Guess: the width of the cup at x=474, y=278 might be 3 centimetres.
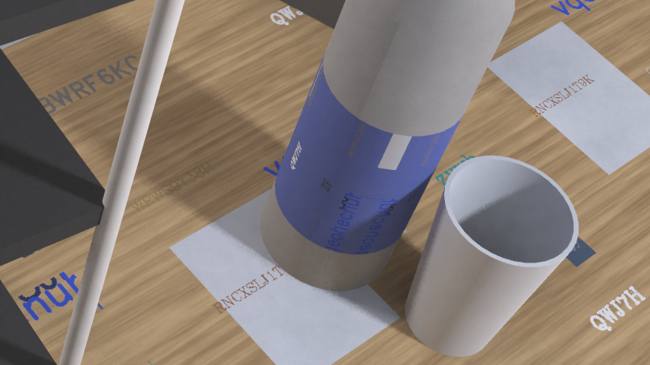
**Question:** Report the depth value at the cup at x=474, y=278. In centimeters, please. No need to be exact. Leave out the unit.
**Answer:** 90

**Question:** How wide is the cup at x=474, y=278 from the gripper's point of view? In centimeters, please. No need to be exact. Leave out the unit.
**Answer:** 7

